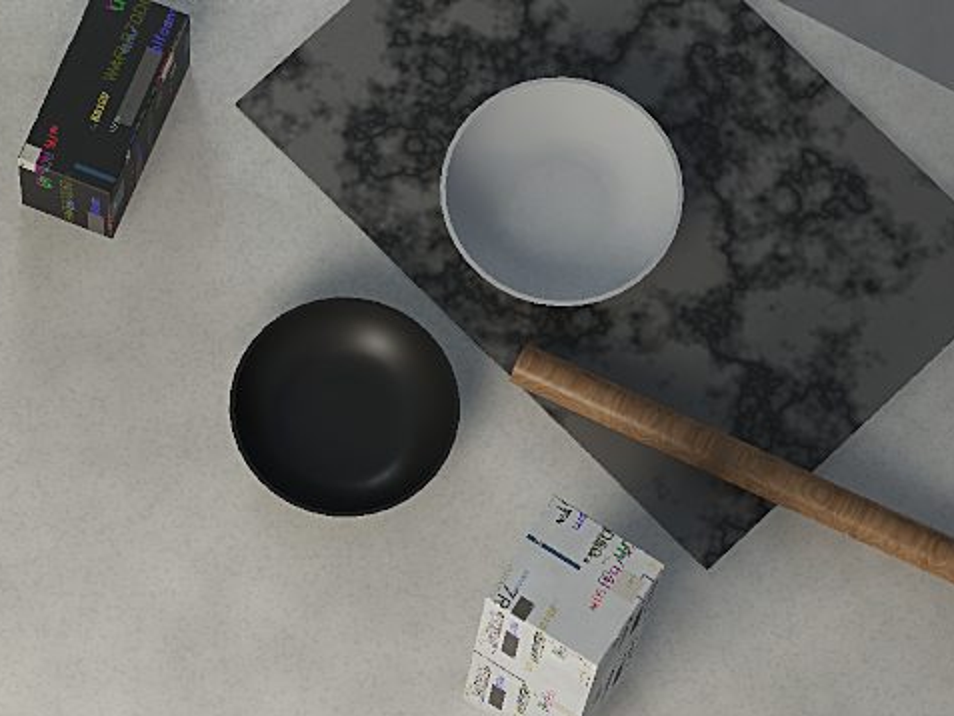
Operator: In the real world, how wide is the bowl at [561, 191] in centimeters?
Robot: 14 centimetres
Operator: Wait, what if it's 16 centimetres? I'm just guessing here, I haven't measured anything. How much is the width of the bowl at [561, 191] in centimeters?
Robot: 14 centimetres
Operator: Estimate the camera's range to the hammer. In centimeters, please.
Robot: 269 centimetres
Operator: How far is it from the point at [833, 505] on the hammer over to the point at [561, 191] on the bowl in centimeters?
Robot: 26 centimetres
